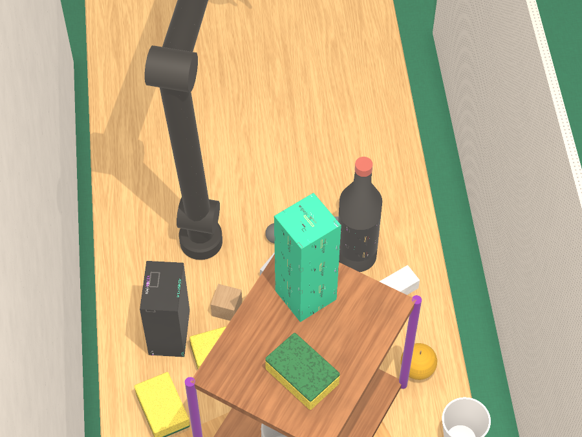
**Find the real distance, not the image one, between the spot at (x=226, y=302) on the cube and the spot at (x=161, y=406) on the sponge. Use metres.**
0.23

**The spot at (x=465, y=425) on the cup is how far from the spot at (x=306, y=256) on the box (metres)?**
0.57

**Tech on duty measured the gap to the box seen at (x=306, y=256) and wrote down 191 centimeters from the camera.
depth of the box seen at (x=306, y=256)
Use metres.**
1.91

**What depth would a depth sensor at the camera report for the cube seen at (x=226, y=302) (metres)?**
2.38

